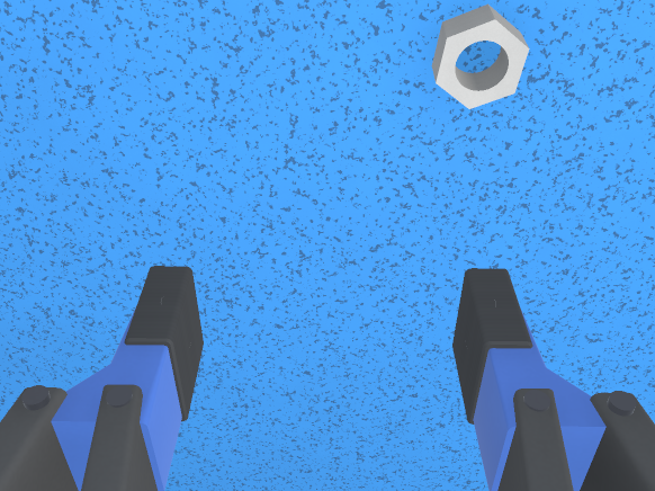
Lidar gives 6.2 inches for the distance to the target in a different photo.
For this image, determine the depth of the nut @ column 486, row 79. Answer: 12.7 inches.
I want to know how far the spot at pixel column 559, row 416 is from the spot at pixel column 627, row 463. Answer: 0.5 inches.
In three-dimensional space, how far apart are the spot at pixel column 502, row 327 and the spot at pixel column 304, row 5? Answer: 9 inches.
